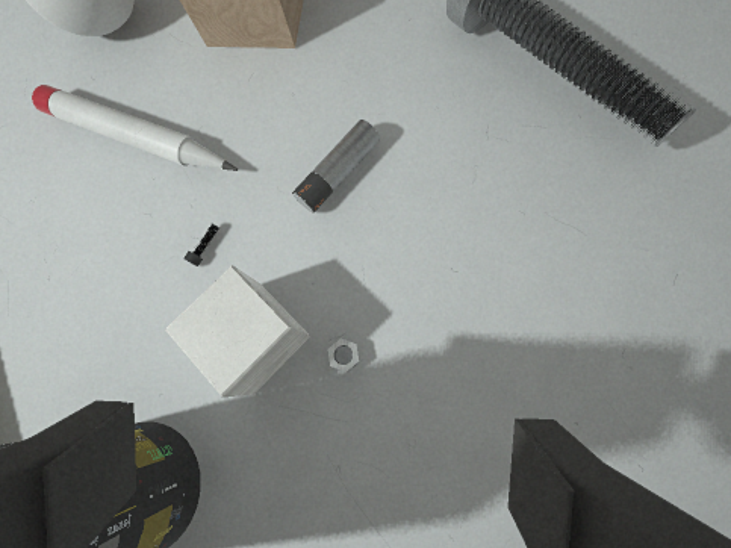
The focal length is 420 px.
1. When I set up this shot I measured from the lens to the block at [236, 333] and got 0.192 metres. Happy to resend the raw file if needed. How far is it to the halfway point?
0.096 metres
